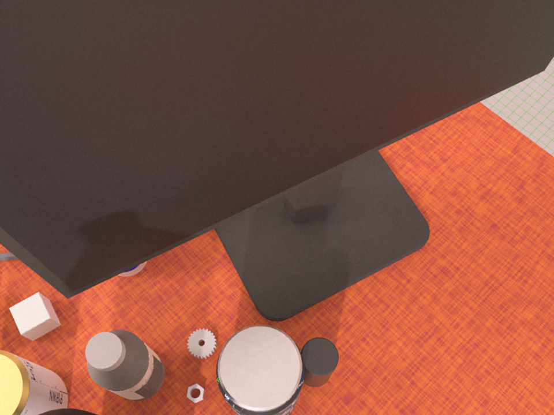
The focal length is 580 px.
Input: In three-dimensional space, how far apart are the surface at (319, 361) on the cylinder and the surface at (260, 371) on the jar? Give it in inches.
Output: 3
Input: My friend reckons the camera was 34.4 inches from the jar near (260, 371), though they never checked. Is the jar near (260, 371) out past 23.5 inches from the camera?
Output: No
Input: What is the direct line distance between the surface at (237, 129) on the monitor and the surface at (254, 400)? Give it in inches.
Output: 8.5
